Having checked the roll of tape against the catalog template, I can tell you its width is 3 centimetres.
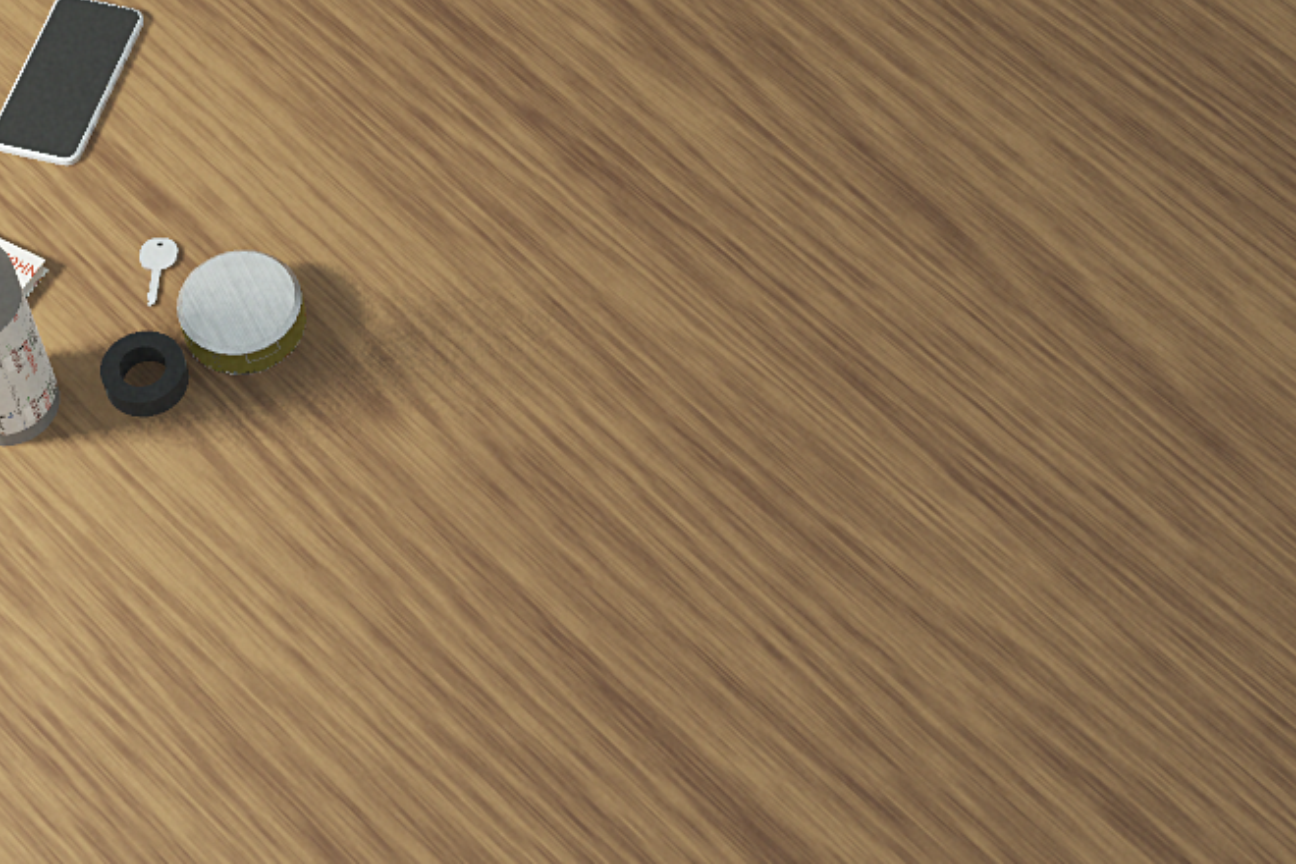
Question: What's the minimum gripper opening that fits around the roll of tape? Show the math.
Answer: Physical span ≈ 3.0 cm (your figure)
No estimate is needed, so the answer is 3.0 cm.
